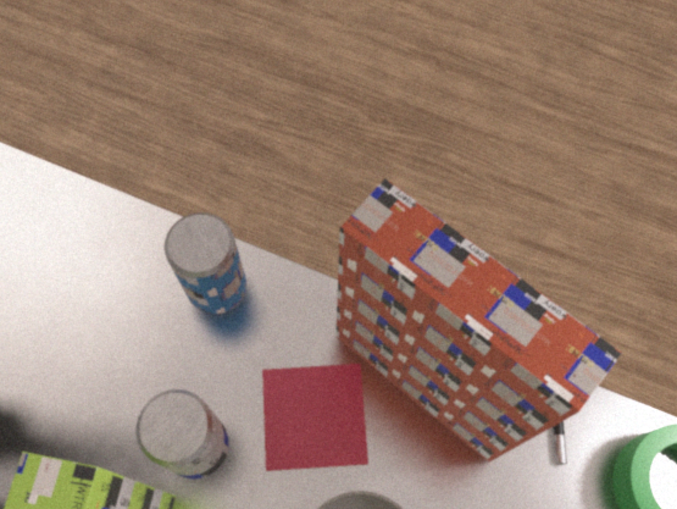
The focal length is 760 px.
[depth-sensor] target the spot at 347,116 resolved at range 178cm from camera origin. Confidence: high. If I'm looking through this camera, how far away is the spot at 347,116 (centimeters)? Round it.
178cm

